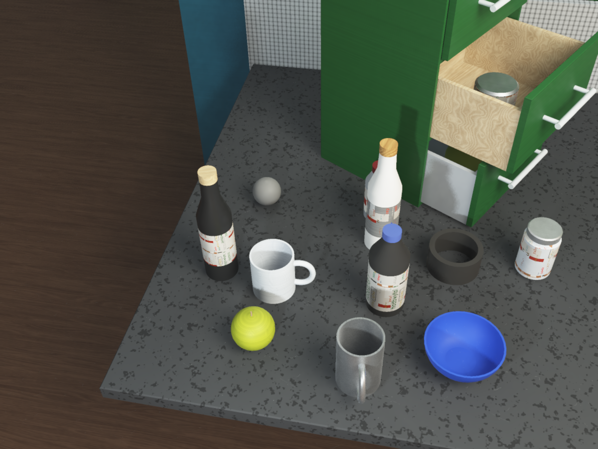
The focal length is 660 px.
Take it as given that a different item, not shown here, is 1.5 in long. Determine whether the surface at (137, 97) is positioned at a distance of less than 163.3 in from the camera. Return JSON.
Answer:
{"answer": true}
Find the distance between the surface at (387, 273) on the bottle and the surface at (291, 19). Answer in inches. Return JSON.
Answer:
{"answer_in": 32.6}
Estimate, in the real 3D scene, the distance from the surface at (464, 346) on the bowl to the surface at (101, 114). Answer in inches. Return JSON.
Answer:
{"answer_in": 94.2}
